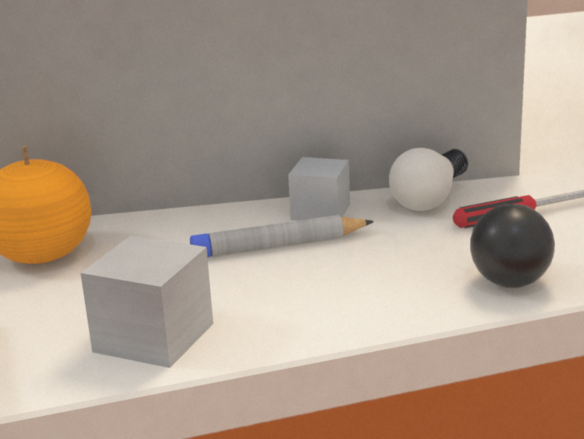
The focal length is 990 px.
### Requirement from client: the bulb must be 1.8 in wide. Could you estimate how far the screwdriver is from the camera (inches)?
22.5

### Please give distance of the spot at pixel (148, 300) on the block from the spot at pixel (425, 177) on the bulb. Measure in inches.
8

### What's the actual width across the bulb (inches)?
1.5

